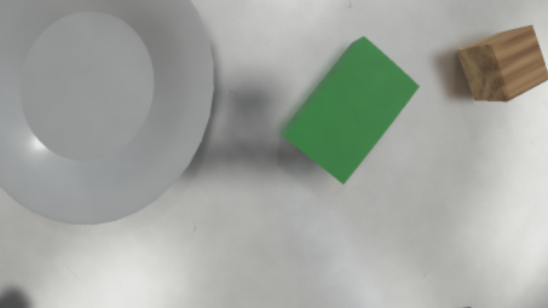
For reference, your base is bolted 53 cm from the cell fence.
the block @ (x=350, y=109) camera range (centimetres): 18.2
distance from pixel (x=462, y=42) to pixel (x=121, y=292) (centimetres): 25.5
